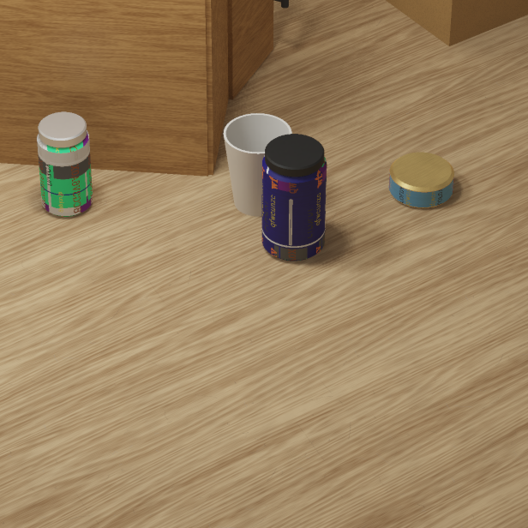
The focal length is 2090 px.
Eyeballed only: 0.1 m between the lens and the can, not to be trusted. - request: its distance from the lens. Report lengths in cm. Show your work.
True size ≈ 8.4 cm
Endpoints: (389, 180), (453, 180)
Apparent size = 453 - 389 = 64 px
Distance from the camera = focal length × true size / apparent size = 2090 × 8.4 / 64 = 274.3 cm
